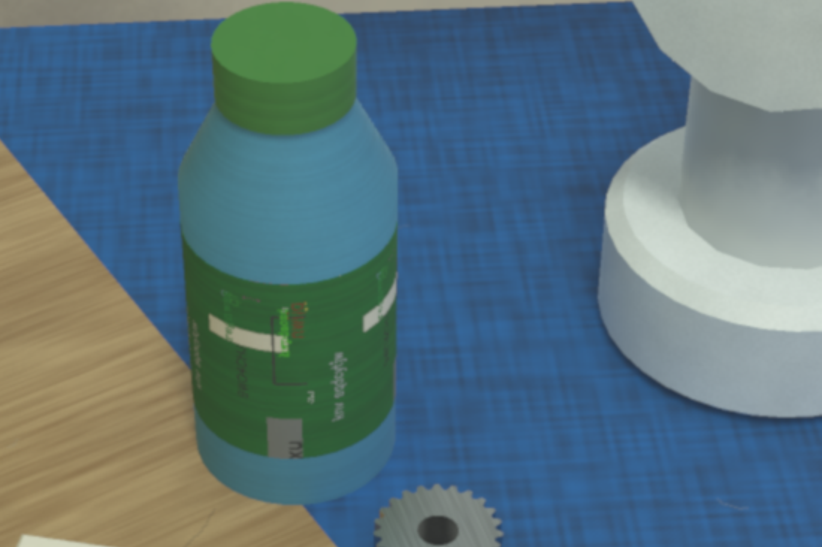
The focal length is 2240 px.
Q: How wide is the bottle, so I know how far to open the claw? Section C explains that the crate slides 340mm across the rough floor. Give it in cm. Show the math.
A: Depth ≈ 48.7 cm
Endpoints: (183, 253), (396, 253)
Span in the image = 396 - 183 = 213 px
Physical span = depth * span in the image / focal length = 48.7 * 213 / 2240 = 4.6 cm
